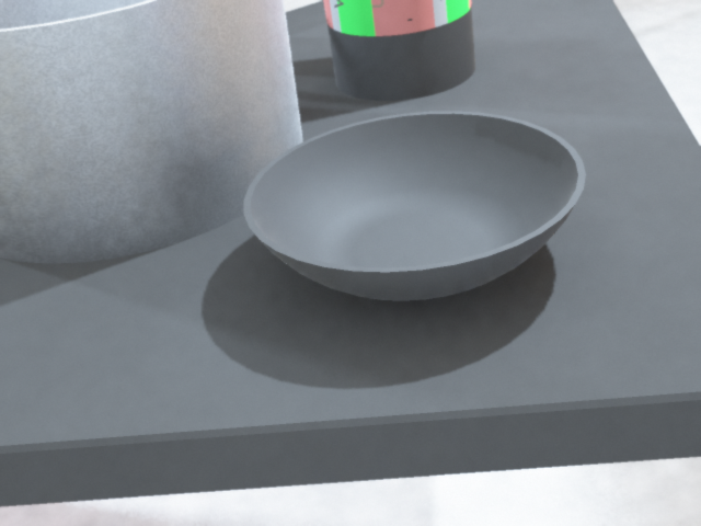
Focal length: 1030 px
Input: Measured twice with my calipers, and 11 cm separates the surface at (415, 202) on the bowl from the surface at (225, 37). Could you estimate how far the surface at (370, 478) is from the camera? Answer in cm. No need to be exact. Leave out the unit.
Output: 36
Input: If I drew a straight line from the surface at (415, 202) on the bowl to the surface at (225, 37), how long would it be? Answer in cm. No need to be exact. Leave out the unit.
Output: 11
